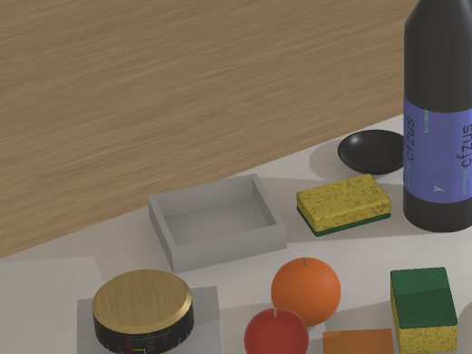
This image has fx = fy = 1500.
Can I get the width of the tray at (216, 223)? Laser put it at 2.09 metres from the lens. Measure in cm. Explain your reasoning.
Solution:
Depth ≈ 209.0 cm (your figure)
Endpoints: (157, 236), (276, 208)
Apparent size = sqrt((276 - 157)^2 + (236 - 208)^2) = 122 px
Actual size = depth * apparent size / focal length = 209.0 * 122 / 1500 = 17.0 cm
